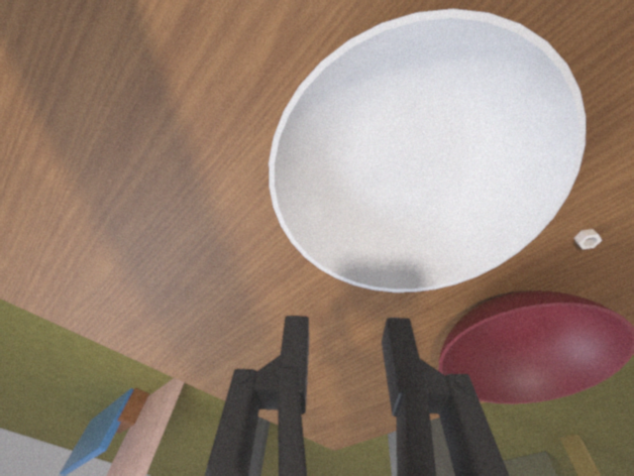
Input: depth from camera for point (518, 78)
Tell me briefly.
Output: Point (518, 78) is at a depth of 162 mm.
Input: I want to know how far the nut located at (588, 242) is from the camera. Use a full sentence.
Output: Relative to the camera, the nut located at (588, 242) sits at a depth of 243 mm.
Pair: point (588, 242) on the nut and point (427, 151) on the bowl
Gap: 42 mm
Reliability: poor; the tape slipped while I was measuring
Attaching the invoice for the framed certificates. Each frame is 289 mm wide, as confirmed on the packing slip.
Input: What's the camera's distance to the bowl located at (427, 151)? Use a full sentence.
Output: Seen from the camera, the bowl located at (427, 151) lies at a depth of 208 mm.
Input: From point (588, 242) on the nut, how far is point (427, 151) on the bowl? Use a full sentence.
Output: The straight-line distance between point (588, 242) on the nut and point (427, 151) on the bowl is 153 mm.
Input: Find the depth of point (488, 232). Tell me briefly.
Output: Point (488, 232) is at a depth of 220 mm.
